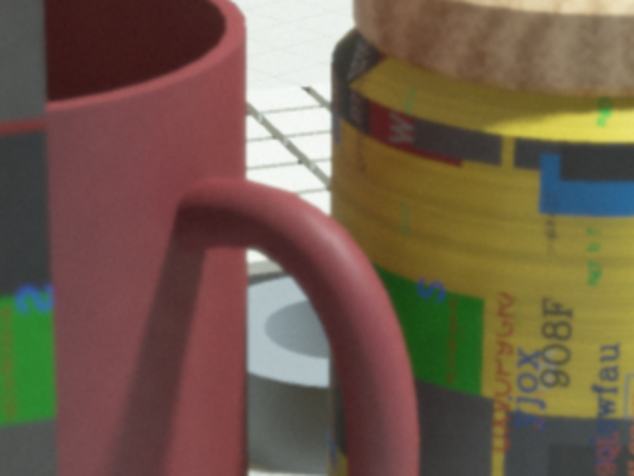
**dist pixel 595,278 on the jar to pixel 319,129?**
approximately 25.4 centimetres

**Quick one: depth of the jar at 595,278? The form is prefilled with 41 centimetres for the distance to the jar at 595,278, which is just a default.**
approximately 38.5 centimetres

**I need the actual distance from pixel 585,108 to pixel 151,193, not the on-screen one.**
approximately 6.5 centimetres

